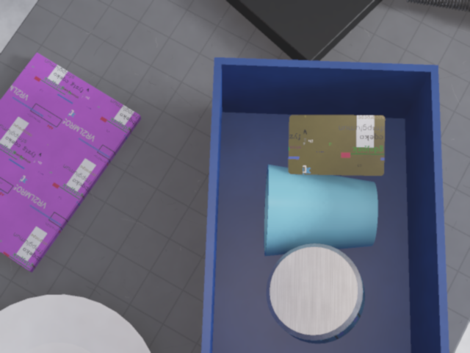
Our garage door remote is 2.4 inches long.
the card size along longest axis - 3.4 inches
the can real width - 3.4 inches
